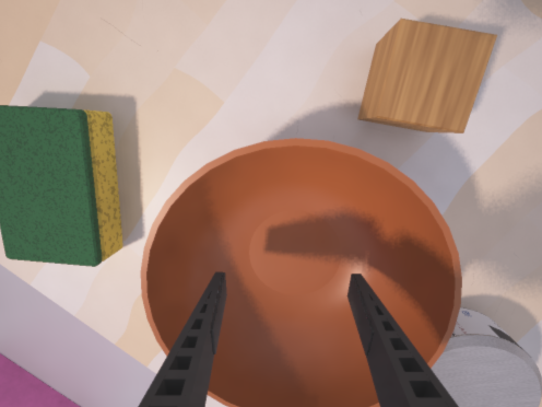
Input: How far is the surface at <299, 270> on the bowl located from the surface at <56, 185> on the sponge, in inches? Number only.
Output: 6
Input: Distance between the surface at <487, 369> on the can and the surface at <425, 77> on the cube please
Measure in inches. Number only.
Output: 6.5
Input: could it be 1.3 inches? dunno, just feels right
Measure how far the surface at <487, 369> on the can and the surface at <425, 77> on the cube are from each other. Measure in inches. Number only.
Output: 6.5
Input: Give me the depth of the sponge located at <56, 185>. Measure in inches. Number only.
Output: 6.4
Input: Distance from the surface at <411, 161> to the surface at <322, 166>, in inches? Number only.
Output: 2.4
